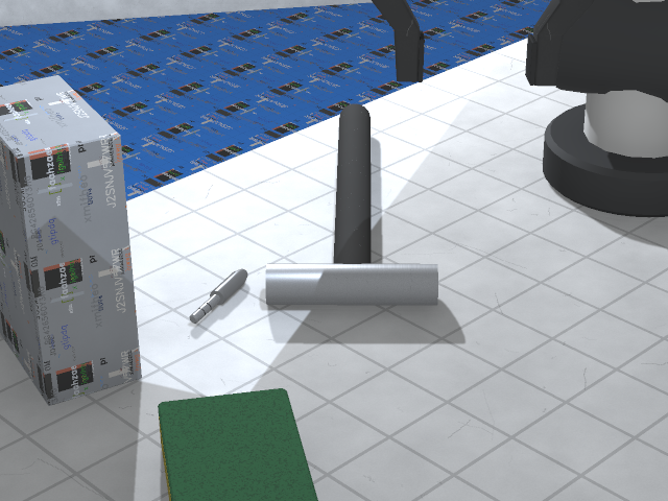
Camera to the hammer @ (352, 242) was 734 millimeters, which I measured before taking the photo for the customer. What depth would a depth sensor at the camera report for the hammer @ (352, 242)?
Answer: 734 millimeters
